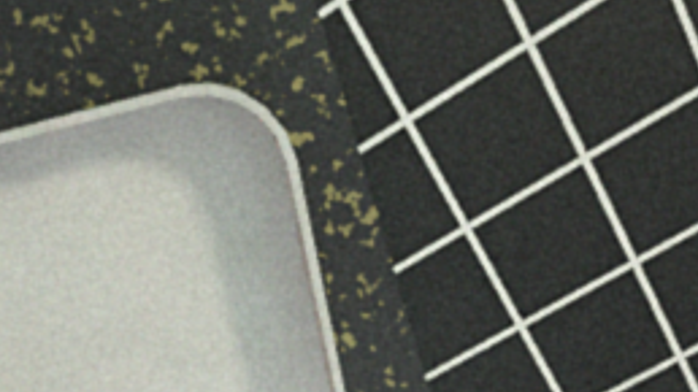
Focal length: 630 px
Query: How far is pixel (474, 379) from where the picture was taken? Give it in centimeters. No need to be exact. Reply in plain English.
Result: Its depth is about 21 centimeters.
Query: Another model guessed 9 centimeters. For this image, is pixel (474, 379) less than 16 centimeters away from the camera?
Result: No
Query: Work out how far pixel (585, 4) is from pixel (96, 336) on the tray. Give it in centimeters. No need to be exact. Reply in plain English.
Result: Around 16 centimeters.
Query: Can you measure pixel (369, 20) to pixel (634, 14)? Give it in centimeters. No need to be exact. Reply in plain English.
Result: The distance is about 7 centimeters.
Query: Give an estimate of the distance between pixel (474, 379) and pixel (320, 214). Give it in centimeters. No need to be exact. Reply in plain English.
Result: I get 7 centimeters.
